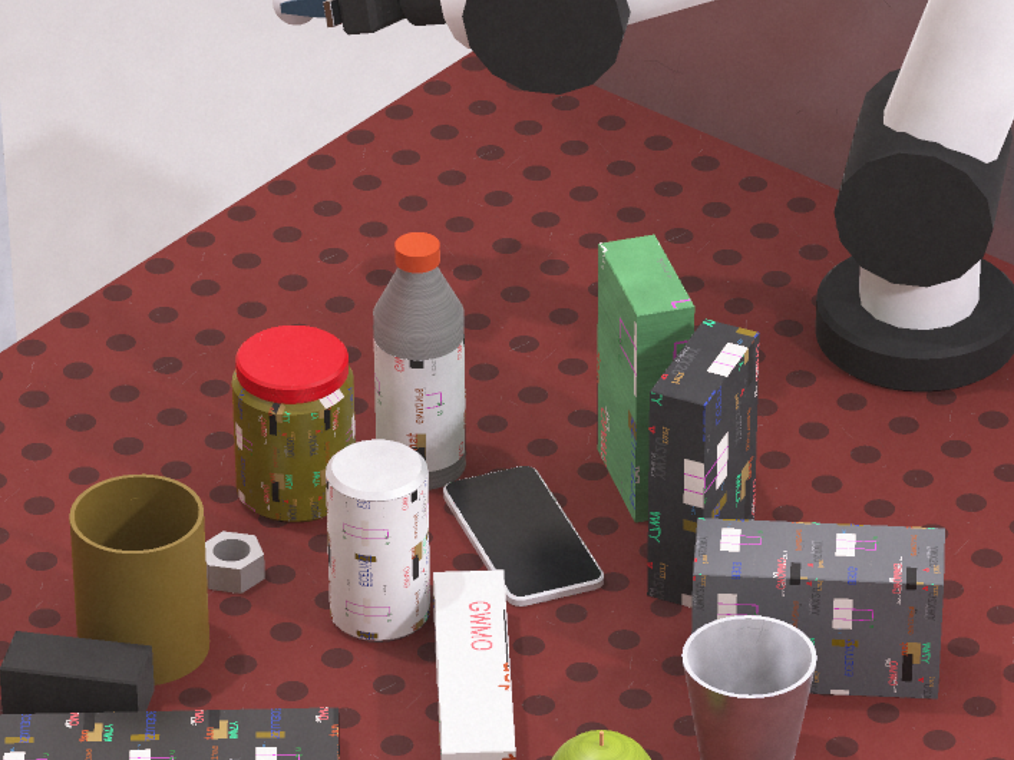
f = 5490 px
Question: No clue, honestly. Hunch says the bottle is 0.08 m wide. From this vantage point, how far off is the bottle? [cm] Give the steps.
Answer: Real span ≈ 6.0 cm
Edge pixels: (375, 361), (464, 360)
Span in the image = √((464 − 375)² + (361 − 360)²) = 89 px
Depth = focal length × real span / span in the image = 5490 × 6.0 / 89 = 370.1 cm
